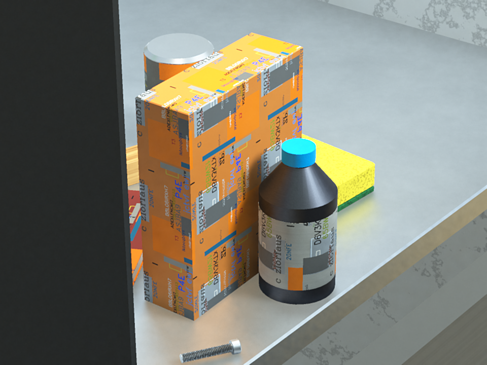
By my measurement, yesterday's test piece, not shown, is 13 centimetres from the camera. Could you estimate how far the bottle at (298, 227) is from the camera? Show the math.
True size ~ 15.0 cm
Edges: (298, 138), (298, 304)
Apparent size = 304 - 138 = 166 px
Focal length ~ 1480 px
Distance from the camera = focal length * true size / apparent size = 1480 * 15.0 / 166 = 133.7 cm
